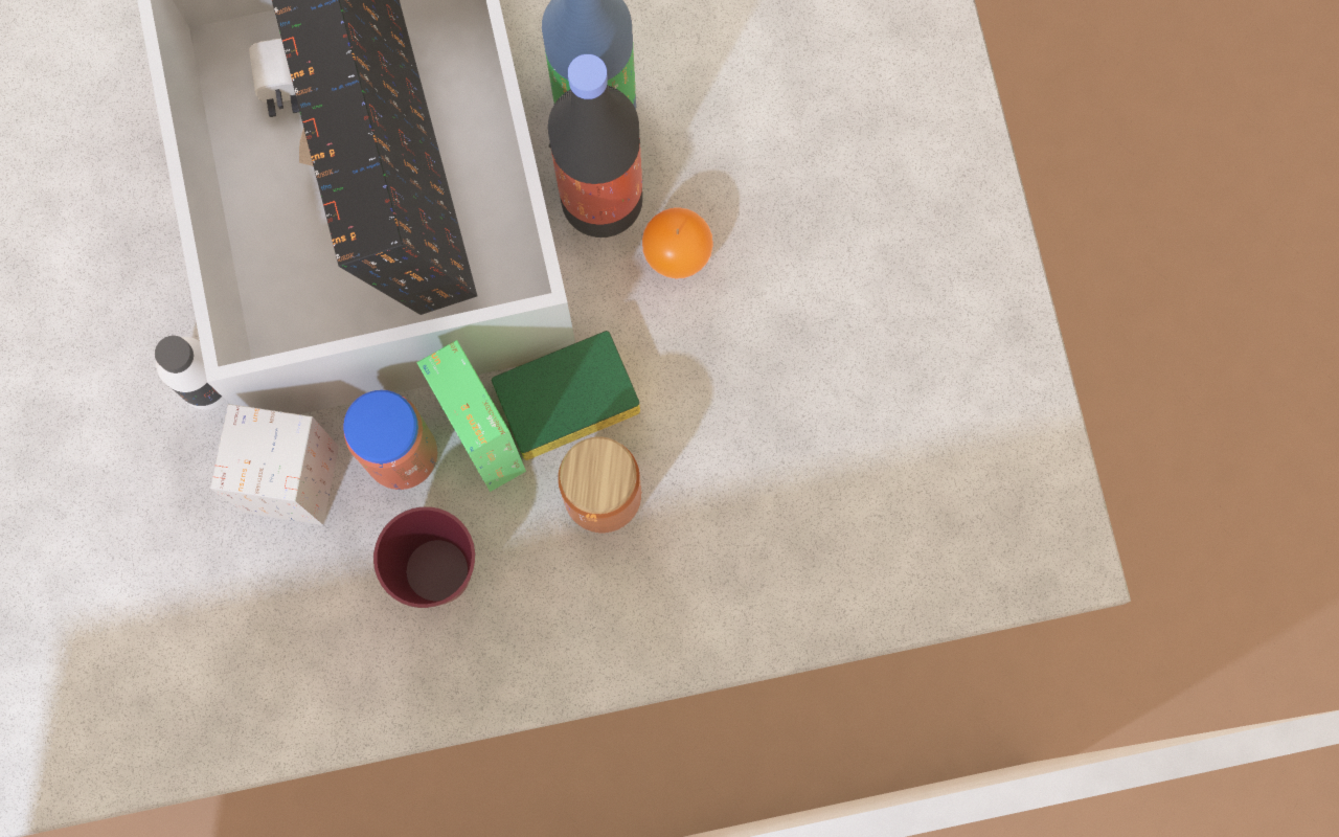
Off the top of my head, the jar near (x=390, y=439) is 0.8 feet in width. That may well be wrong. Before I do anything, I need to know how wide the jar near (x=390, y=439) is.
0.2 feet
